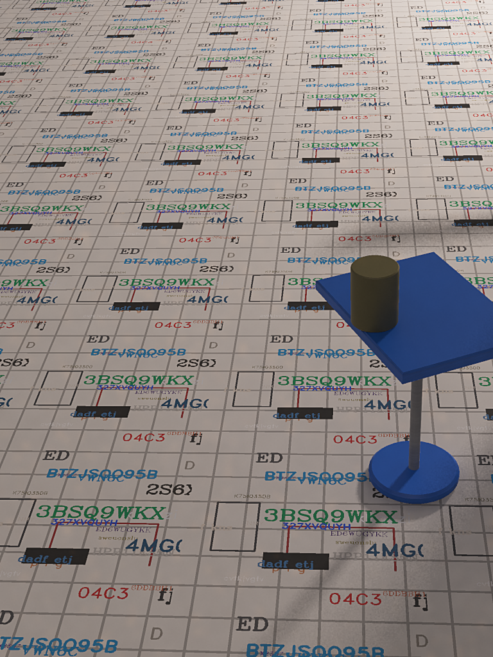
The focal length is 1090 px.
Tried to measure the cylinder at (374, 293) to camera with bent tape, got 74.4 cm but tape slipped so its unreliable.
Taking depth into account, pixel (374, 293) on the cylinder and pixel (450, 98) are 75.2 cm apart.
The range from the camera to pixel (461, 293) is 67.4 cm.
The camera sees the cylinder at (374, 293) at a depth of 62.7 cm.
